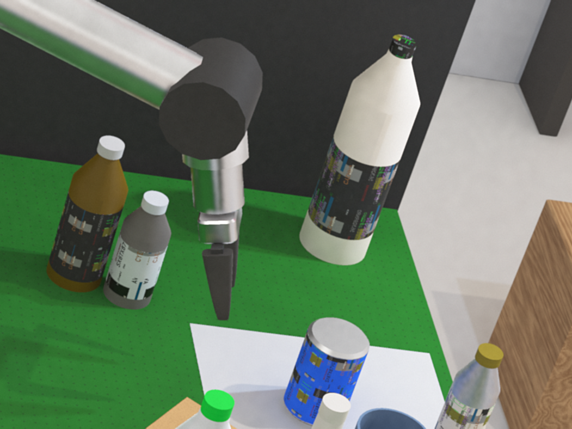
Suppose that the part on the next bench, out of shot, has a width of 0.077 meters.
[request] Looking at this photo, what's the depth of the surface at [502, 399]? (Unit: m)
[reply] Around 4.79 meters.
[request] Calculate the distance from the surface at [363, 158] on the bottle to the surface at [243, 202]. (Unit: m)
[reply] Around 0.35 meters.
